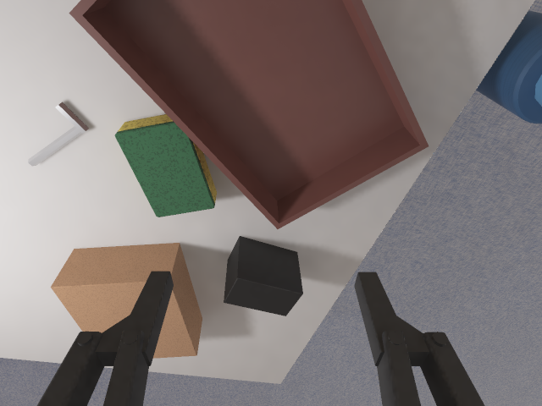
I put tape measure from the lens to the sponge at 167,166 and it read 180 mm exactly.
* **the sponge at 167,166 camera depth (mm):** 180
